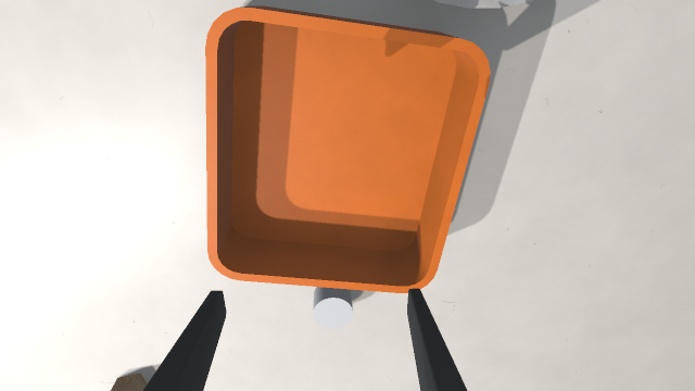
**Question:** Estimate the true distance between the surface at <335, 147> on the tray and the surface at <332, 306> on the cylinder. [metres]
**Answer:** 0.125 m

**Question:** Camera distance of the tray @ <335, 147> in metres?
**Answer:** 0.283 m

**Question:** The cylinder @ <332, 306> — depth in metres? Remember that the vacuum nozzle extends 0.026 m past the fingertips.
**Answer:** 0.319 m

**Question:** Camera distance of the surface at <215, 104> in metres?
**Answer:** 0.223 m

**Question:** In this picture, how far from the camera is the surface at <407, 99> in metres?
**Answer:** 0.271 m

